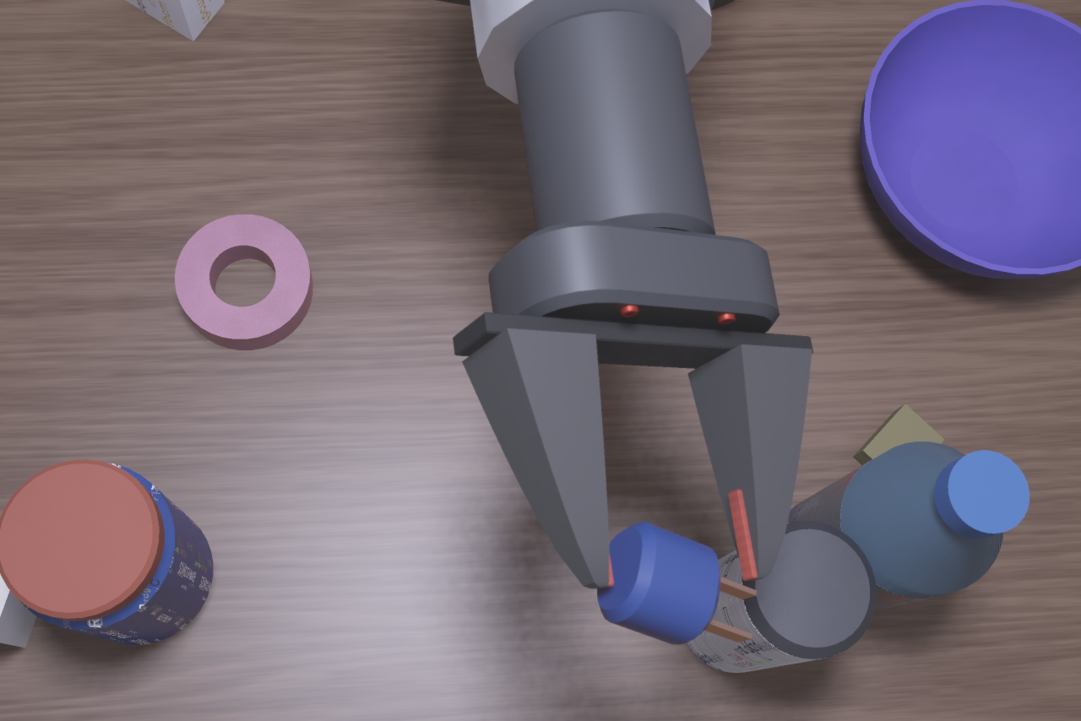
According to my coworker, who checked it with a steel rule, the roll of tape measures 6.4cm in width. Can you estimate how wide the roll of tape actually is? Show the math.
Actual size = 6.4 cm, as given
Answer: 6.4 cm
